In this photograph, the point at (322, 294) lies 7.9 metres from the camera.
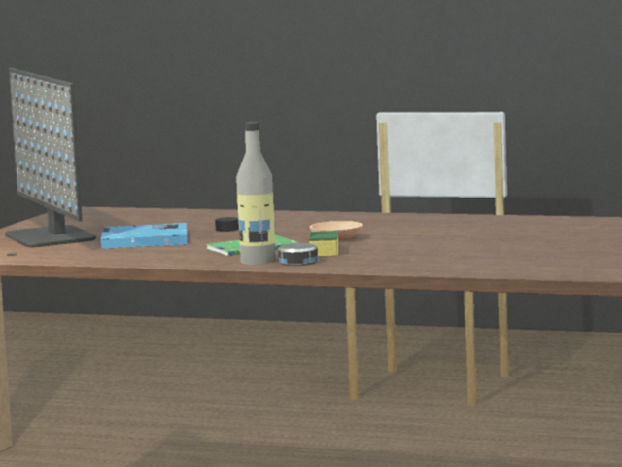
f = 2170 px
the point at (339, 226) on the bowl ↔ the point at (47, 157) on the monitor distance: 0.7 metres
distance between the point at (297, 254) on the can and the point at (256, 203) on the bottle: 0.14 metres
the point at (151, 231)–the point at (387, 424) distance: 1.66 metres
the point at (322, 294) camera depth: 7.9 metres
